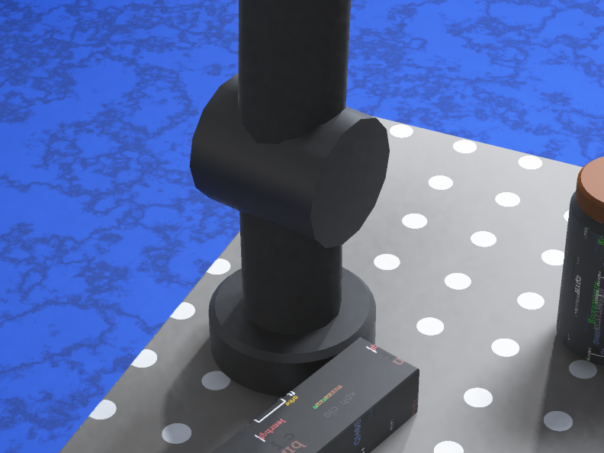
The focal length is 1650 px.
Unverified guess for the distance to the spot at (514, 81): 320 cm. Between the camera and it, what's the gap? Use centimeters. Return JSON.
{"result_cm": 258.3}
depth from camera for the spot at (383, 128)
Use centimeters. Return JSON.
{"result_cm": 95}
